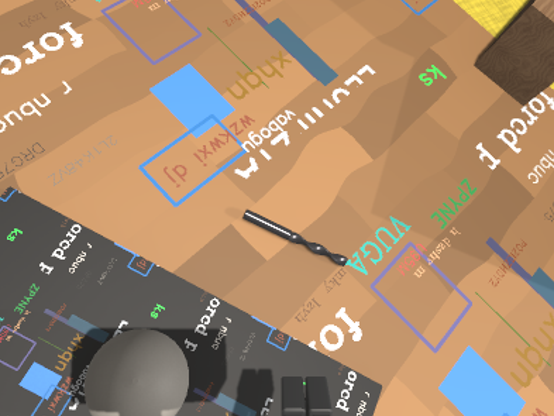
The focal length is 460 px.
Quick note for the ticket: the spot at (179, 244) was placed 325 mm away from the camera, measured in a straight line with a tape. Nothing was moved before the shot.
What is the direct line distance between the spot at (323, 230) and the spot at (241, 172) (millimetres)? 76 mm.
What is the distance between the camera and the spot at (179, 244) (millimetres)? 325 mm.
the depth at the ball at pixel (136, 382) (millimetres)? 228 mm.
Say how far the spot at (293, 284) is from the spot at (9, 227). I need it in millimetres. 191 mm.
